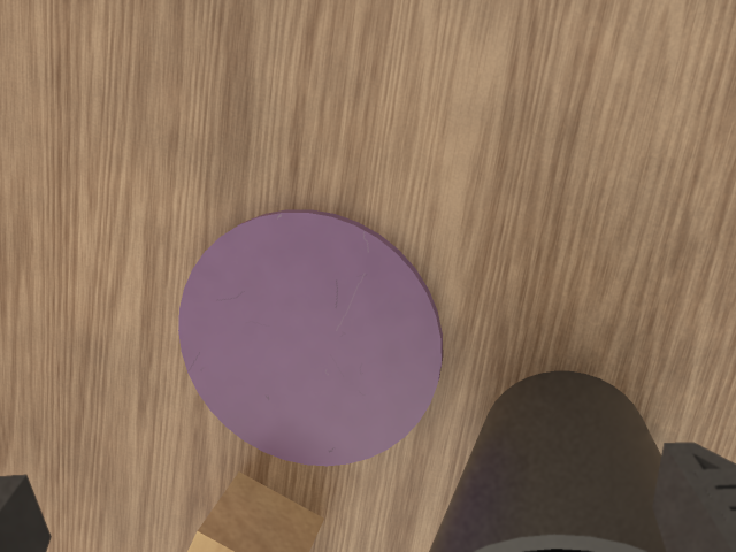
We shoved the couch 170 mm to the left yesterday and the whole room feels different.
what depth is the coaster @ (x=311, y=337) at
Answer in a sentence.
In camera coordinates, the coaster @ (x=311, y=337) has a depth of 242 mm.

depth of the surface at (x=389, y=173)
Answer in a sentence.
Along the camera's viewing axis, the surface at (x=389, y=173) is 224 mm out.

